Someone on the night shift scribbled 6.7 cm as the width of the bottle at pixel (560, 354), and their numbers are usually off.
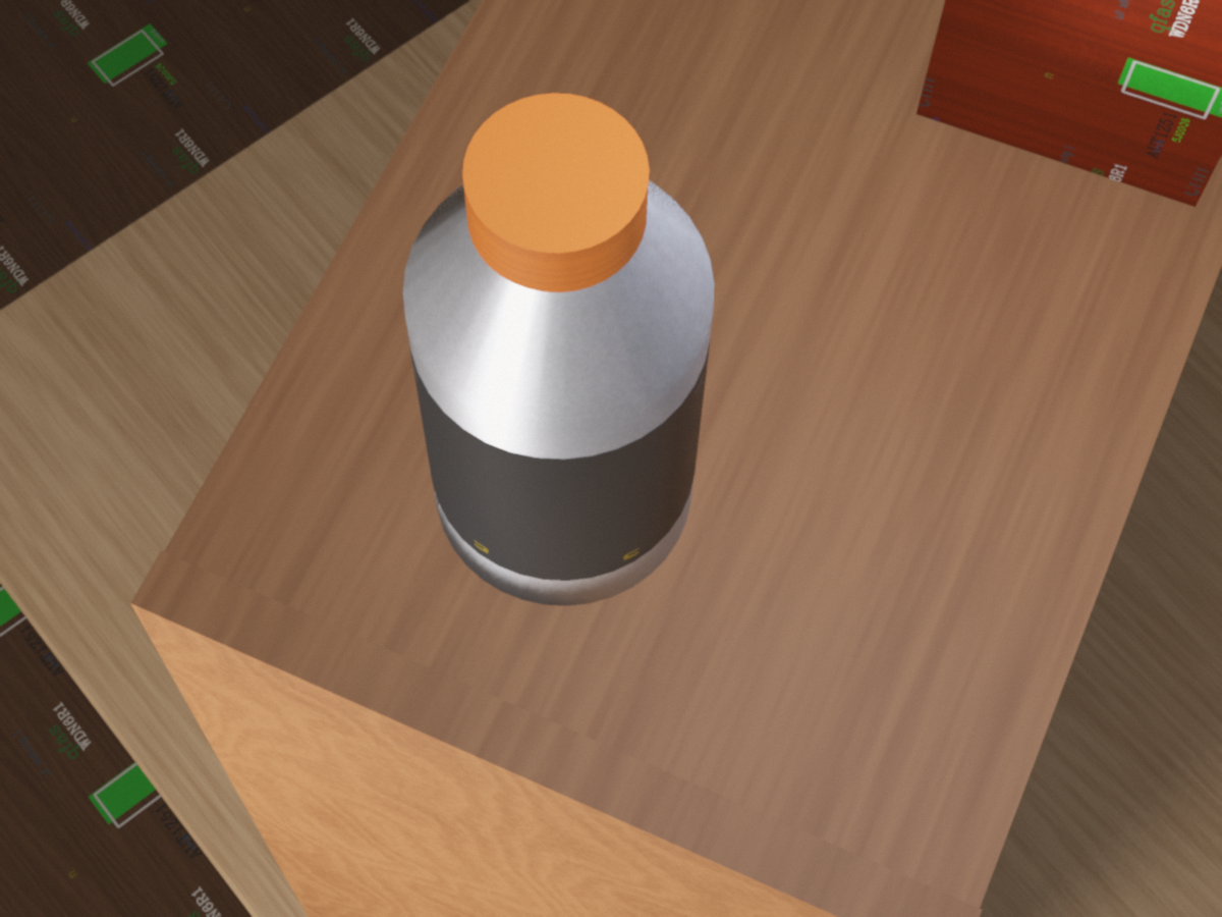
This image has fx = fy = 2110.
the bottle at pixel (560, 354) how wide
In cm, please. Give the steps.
Depth ≈ 37.4 cm
Endpoints: (413, 371), (710, 327)
Span in the image = √((710 − 413)² + (371 − 327)²) = 300 px
Physical span = depth × span in the image ÷ focal length = 37.4 × 300 ÷ 2110 = 5.3 cm
